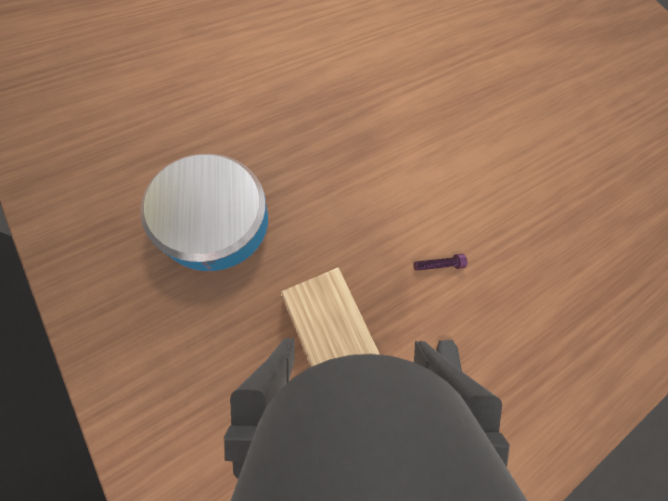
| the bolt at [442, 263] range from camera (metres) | 0.25 |
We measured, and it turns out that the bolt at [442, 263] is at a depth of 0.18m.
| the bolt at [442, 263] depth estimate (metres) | 0.18 |
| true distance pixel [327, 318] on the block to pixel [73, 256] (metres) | 0.14 |
